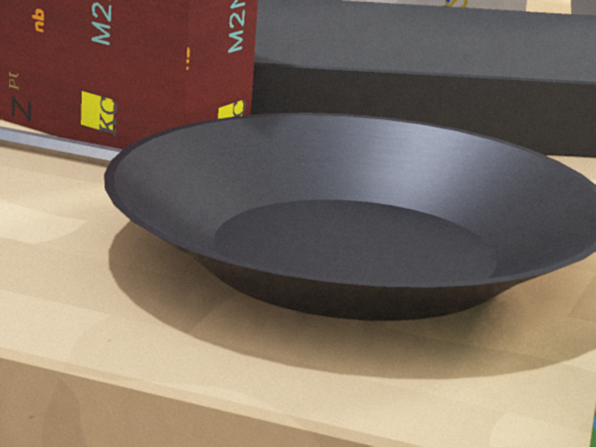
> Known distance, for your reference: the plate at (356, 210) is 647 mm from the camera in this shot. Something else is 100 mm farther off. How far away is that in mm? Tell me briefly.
It works out to 747 mm.
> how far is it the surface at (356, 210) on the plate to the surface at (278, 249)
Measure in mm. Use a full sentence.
The vector from the surface at (356, 210) on the plate to the surface at (278, 249) has a length of 51 mm.
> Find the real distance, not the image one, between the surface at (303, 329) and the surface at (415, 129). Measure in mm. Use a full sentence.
The distance from the surface at (303, 329) to the surface at (415, 129) is 146 mm.
